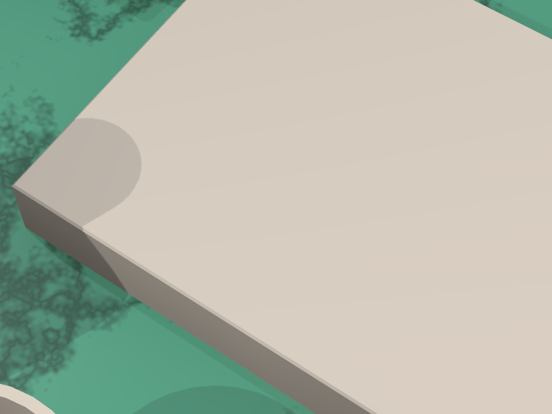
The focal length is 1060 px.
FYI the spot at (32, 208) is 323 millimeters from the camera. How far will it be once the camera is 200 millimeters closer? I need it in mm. That comes to 123 millimeters.
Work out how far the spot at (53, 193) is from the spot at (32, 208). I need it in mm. It comes to 10 millimeters.
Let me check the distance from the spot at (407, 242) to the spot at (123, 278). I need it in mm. Straight line: 87 millimeters.
